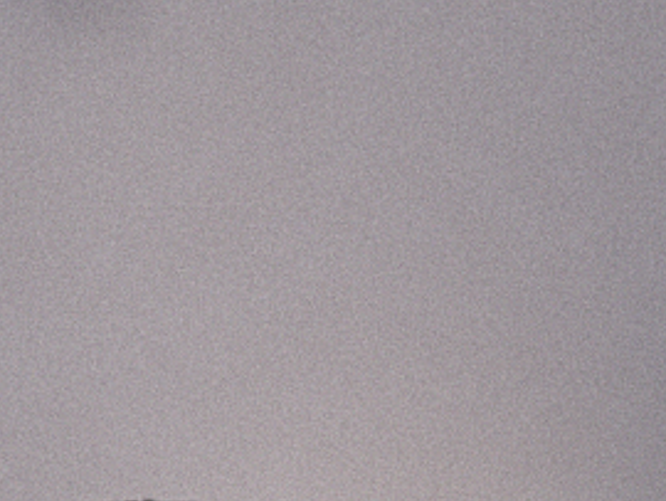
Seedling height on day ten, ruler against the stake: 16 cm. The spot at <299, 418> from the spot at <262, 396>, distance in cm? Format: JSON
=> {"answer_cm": 1}
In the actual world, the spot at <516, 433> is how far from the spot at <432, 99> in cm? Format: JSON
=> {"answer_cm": 8}
